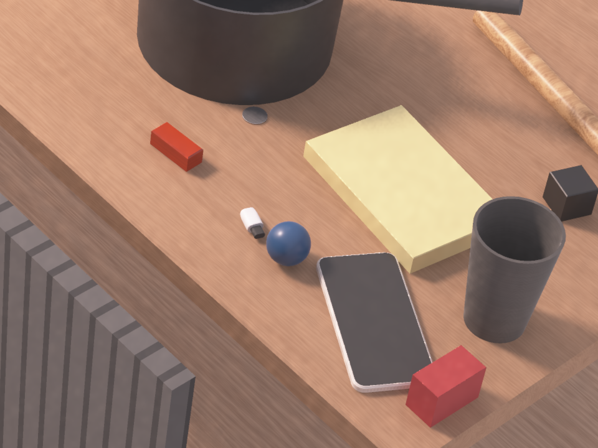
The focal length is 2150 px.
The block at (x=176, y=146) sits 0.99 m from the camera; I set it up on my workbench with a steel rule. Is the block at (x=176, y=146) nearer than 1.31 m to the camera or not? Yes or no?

Yes.

